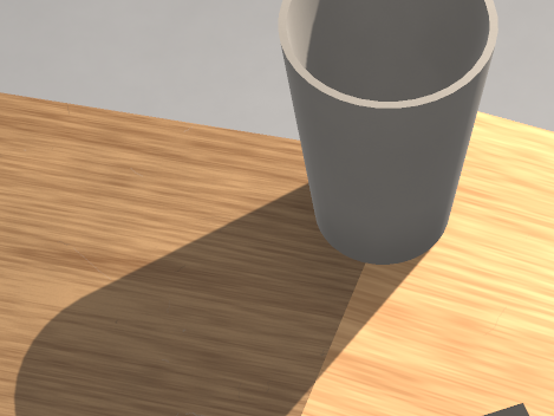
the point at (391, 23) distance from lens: 0.7 m.
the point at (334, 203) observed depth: 0.7 m.
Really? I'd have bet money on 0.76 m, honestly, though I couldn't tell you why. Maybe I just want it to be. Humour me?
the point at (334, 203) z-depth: 0.7 m.
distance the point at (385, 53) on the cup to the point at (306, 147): 0.06 m.
